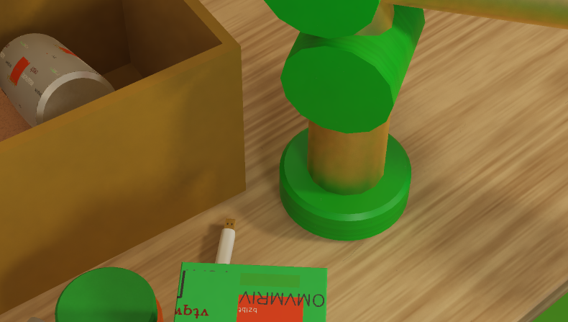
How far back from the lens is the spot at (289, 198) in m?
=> 0.872 m
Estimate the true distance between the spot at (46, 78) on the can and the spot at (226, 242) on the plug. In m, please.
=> 0.195 m
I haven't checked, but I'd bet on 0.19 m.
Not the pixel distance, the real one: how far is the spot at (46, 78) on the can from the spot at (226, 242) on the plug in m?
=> 0.195 m
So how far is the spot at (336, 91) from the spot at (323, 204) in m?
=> 0.133 m
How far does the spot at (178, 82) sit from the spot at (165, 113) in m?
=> 0.029 m
